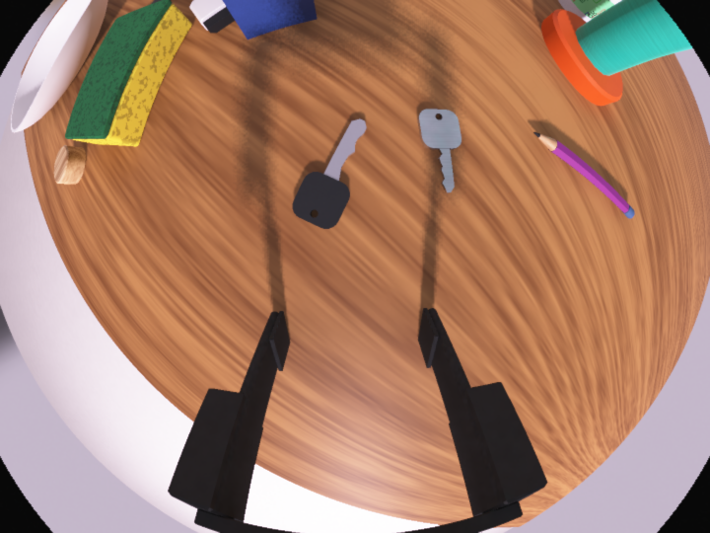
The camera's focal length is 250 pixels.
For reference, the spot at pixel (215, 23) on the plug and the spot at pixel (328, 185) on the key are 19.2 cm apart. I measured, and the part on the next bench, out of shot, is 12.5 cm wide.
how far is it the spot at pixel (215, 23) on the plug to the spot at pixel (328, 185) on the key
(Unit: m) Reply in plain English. The straight-line distance between the spot at pixel (215, 23) on the plug and the spot at pixel (328, 185) on the key is 0.192 m.
